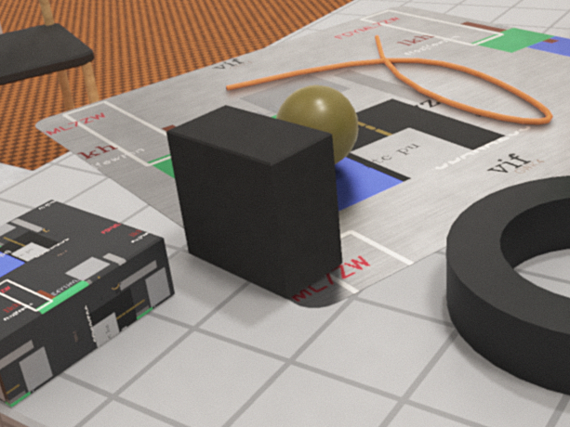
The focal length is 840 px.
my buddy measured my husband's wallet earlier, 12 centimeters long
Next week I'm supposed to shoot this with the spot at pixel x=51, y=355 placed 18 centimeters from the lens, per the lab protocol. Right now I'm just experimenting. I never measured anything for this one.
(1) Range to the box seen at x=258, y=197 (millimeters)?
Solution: 317 millimetres
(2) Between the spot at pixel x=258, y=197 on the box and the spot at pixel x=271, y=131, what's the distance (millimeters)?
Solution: 30 millimetres
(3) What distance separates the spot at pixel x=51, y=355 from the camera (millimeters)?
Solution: 299 millimetres
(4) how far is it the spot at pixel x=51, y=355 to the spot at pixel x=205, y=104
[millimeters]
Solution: 274 millimetres
